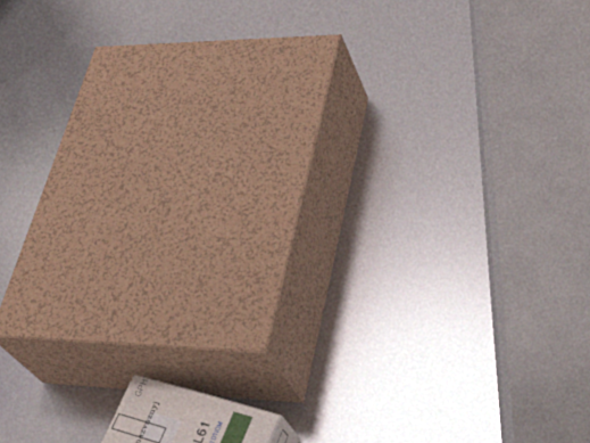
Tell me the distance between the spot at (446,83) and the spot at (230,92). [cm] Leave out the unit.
11.3
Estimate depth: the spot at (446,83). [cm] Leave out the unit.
59.1
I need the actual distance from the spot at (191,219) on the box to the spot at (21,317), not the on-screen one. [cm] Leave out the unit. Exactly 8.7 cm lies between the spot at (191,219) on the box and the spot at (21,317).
8.7
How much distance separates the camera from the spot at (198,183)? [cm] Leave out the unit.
52.1
